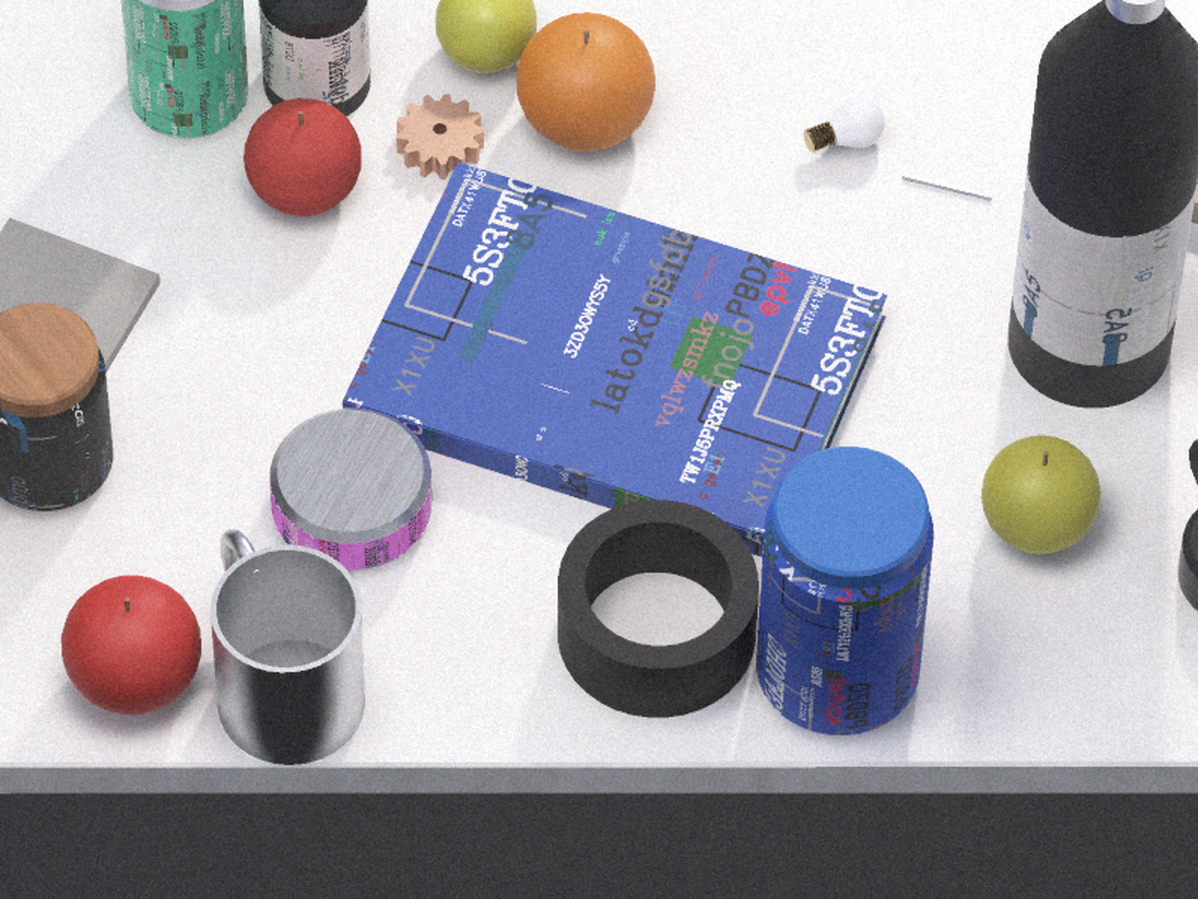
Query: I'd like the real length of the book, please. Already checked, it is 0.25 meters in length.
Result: From what you told me, 0.25 meters.
